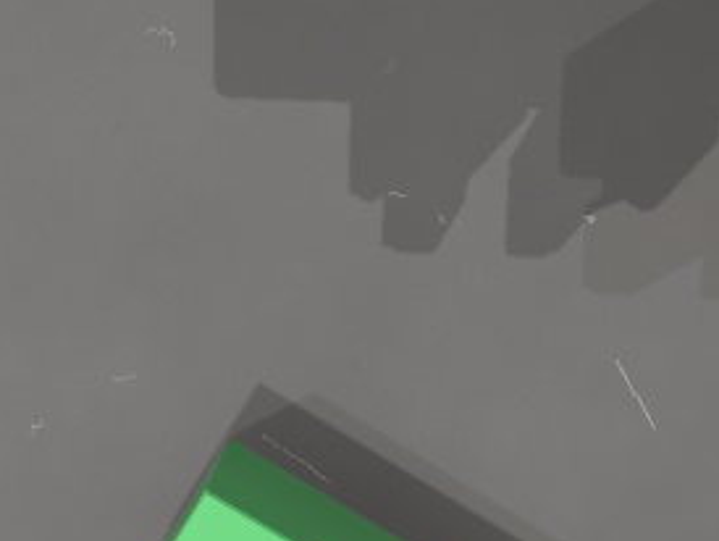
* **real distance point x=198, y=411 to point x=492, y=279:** 8.2 cm
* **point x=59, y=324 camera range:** 22.4 cm
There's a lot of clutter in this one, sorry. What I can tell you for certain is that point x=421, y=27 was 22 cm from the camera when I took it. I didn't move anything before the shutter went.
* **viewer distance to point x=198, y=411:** 23.1 cm
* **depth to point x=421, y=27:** 22 cm
